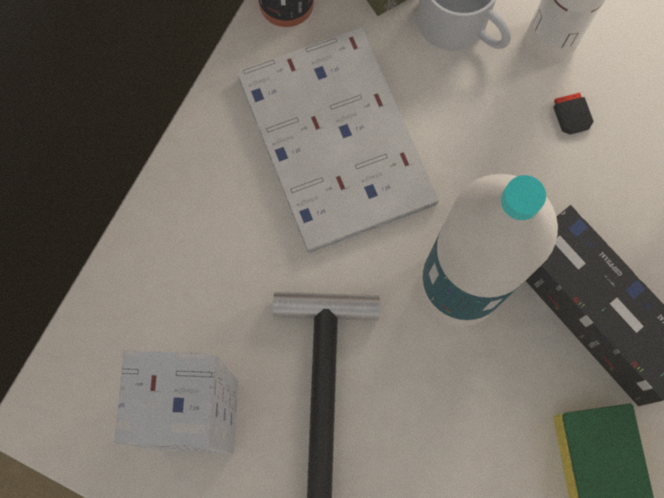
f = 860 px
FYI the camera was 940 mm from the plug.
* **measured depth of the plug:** 940 mm
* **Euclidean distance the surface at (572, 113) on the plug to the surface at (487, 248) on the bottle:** 353 mm
